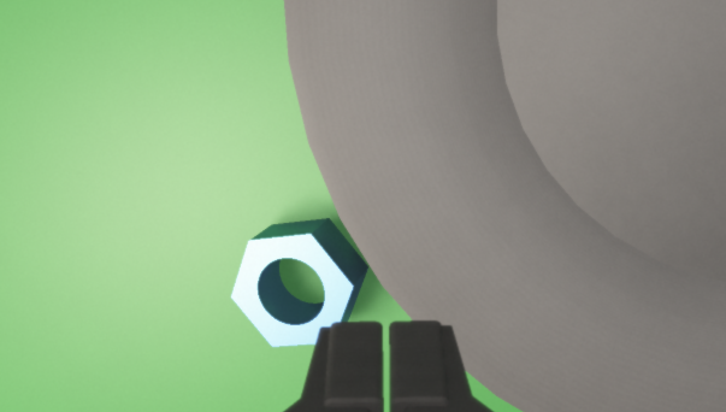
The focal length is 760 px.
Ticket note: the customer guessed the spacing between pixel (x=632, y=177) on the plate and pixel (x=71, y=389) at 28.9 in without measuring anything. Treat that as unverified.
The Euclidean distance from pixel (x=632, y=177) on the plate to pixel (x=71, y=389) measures 7.8 in.
